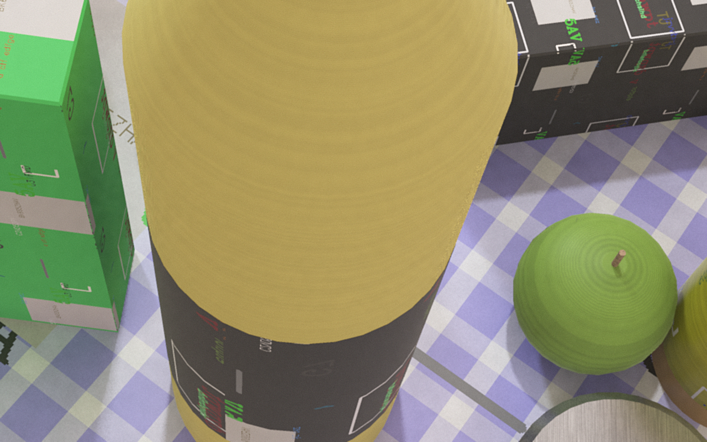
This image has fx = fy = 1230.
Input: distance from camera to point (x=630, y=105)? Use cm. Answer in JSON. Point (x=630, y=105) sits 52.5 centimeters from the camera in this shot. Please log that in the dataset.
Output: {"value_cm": 52.5}
